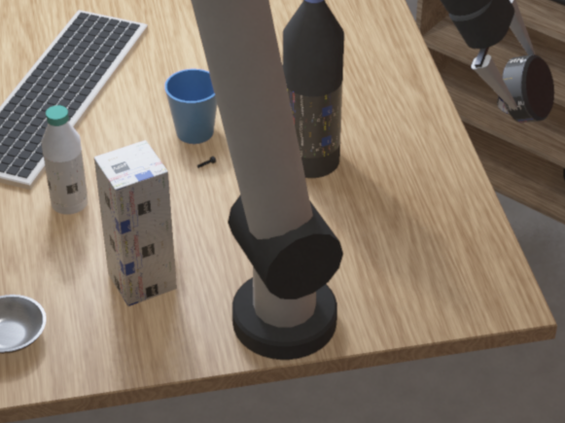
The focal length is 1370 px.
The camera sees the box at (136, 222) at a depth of 5.8 feet.
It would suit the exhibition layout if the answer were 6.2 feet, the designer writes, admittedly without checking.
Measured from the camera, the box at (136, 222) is 5.8 feet away.
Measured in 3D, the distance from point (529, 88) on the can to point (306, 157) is 1.4 feet.
